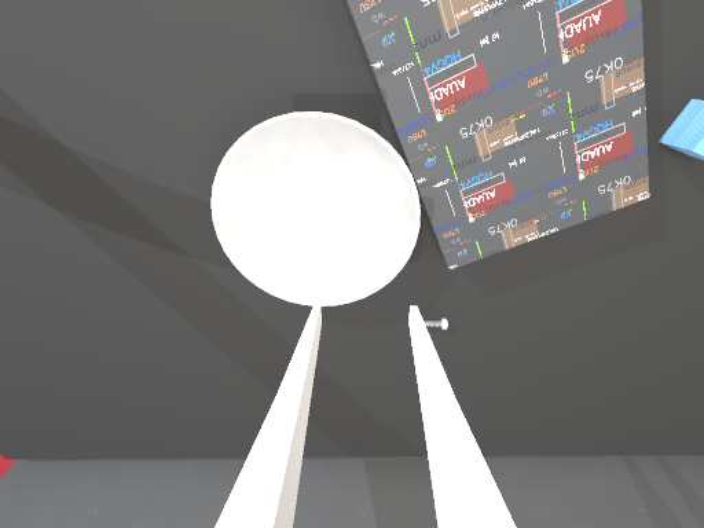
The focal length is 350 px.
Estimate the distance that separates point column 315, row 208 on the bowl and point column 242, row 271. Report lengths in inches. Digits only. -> 3.4
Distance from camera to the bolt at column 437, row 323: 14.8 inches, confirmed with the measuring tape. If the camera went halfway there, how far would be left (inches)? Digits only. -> 7.4
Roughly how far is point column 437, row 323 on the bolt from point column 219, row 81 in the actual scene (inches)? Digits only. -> 11.8
